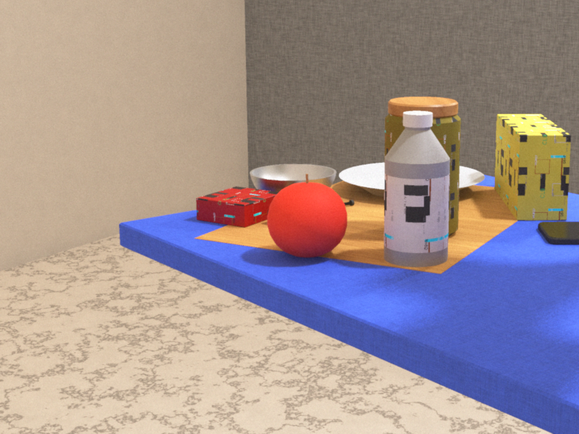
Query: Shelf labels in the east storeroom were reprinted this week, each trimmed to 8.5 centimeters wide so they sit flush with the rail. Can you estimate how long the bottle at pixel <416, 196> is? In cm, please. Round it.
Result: Approximately 16 centimeters.
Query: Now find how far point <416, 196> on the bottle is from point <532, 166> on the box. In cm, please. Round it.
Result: ~25 centimeters
